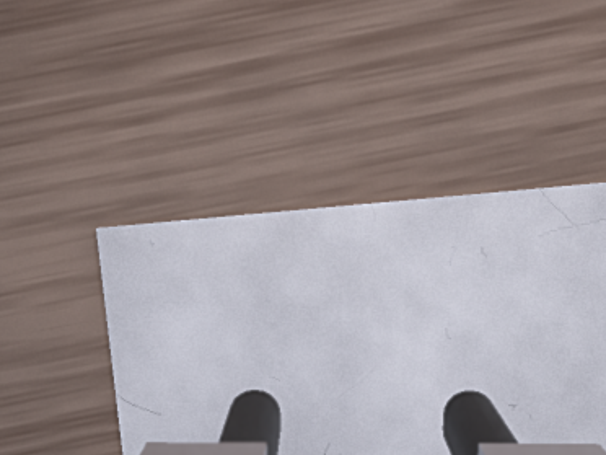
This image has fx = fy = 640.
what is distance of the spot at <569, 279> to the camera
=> 243 mm
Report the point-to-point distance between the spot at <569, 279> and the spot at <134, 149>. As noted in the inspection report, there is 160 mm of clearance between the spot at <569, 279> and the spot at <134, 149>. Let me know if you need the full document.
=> 160 mm
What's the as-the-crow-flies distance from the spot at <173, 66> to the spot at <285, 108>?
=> 41 mm
